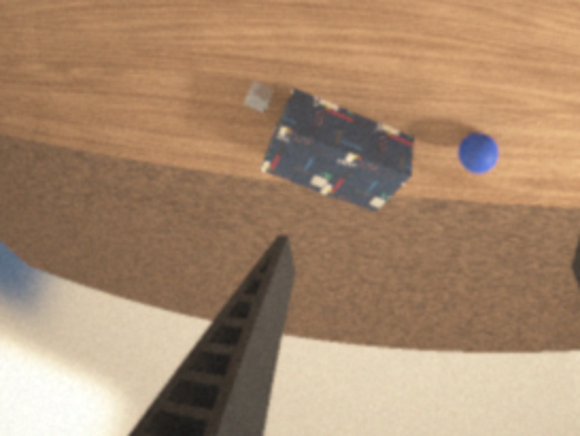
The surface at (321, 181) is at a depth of 44.2 cm.
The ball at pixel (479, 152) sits 38 cm from the camera.
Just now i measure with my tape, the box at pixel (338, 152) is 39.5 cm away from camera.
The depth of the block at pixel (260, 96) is 40.6 cm.
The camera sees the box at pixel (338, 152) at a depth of 39.5 cm.
